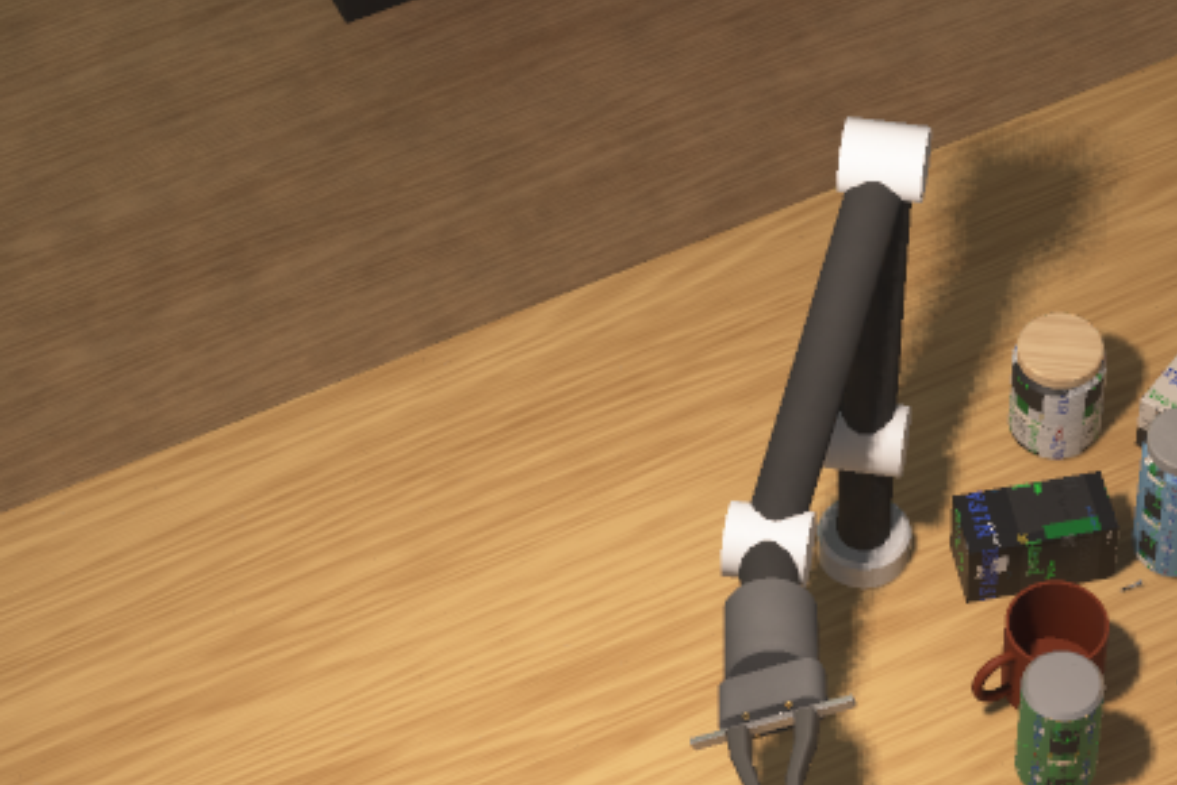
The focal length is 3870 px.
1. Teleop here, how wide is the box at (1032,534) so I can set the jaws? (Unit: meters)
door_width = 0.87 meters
0.08 meters
